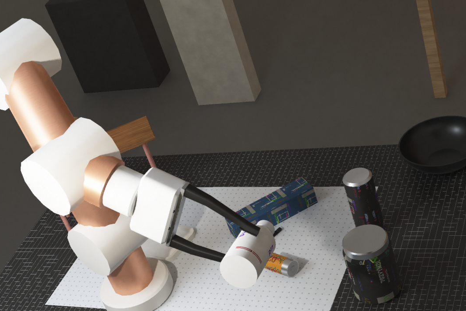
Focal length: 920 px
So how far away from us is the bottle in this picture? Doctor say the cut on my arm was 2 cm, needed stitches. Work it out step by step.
Real size ~ 5.7 cm
Opposite edges: (233, 243), (266, 263)
Size in the image = sqrt((266 - 233)**2 + (263 - 243)**2) = 39 px
Depth = focal length * real size / size in the image = 920 * 5.7 / 39 = 134.5 cm
